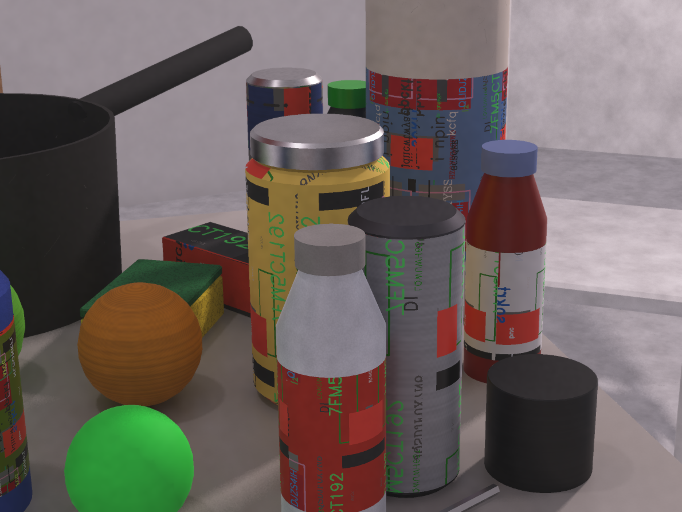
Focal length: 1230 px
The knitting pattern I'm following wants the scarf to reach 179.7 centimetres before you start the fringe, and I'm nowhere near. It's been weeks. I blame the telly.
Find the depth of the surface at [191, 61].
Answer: Measured from the camera, the surface at [191, 61] is 93.4 centimetres away.
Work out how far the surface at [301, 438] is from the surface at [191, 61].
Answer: Measured point to point, the surface at [301, 438] and the surface at [191, 61] are 47.5 centimetres apart.
